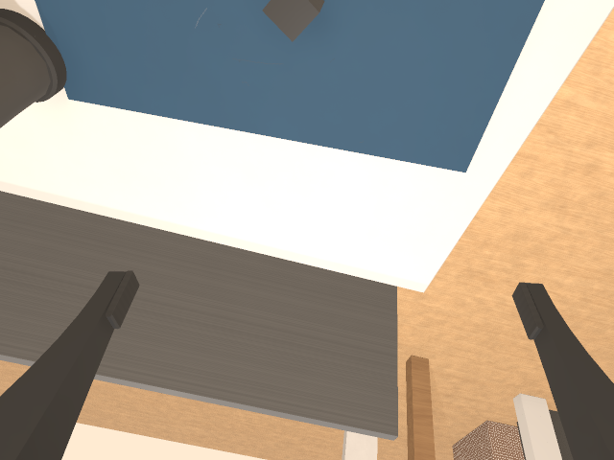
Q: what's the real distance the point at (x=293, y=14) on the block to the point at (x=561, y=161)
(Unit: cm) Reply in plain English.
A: The direct distance between the point at (x=293, y=14) on the block and the point at (x=561, y=161) works out to 137cm.
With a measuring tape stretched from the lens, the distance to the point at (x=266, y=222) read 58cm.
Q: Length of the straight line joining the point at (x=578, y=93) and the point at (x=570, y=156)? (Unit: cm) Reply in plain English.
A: The Euclidean distance from the point at (x=578, y=93) to the point at (x=570, y=156) measures 24cm.
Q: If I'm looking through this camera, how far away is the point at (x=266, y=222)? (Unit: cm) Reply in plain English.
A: The depth of the point at (x=266, y=222) is 58cm.
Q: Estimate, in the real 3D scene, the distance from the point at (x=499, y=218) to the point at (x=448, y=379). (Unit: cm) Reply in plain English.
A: A straight line from the point at (x=499, y=218) to the point at (x=448, y=379) would be 140cm long.
